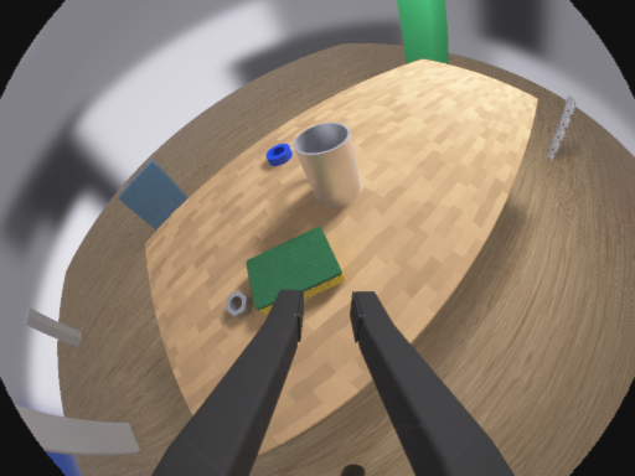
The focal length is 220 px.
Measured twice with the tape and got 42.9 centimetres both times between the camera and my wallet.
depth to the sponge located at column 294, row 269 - 25.5 centimetres
